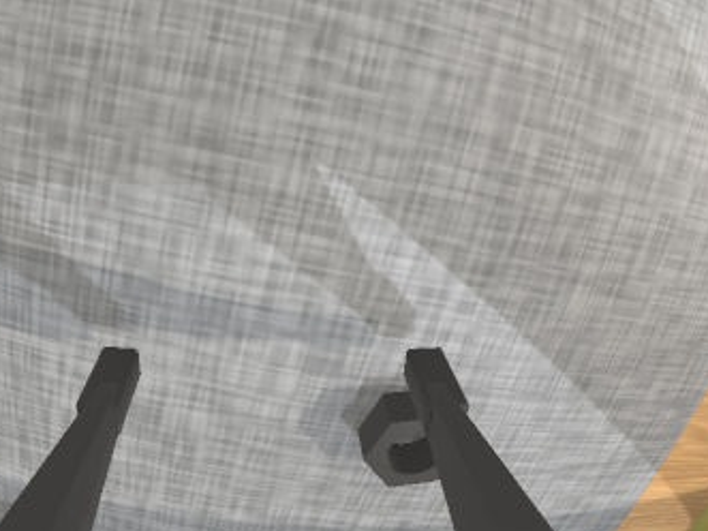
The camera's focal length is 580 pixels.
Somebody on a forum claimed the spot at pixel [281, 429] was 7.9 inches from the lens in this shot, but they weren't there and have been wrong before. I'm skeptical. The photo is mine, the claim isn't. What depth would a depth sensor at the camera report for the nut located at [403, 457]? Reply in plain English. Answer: In camera coordinates, the nut located at [403, 457] has a depth of 6.7 inches.
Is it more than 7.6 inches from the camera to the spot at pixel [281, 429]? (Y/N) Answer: N
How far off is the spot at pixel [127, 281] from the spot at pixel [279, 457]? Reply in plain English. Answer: The straight-line distance between the spot at pixel [279, 457] and the spot at pixel [127, 281] is 2.8 inches.
